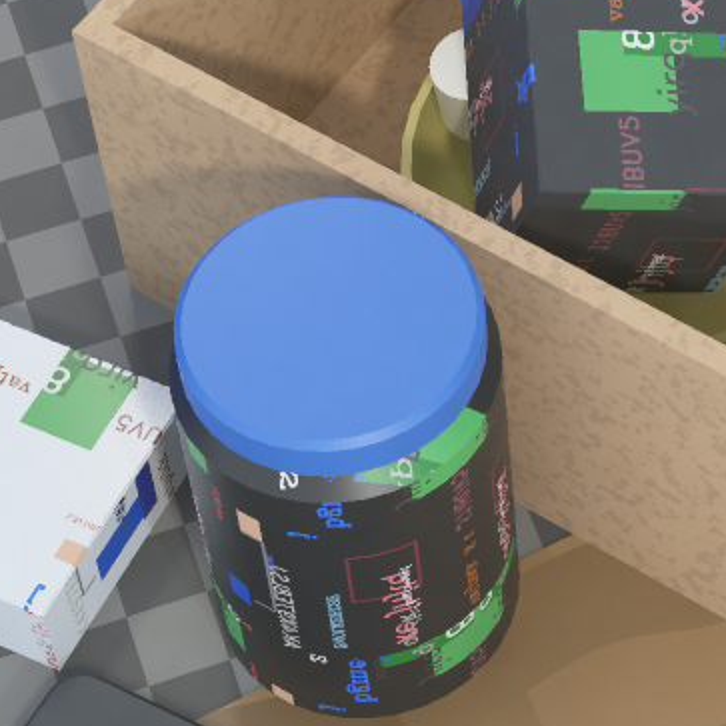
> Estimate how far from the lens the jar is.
80.6 cm
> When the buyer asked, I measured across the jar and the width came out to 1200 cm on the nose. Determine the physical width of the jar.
1200 cm can't be right. It looks like about 8.2 cm.
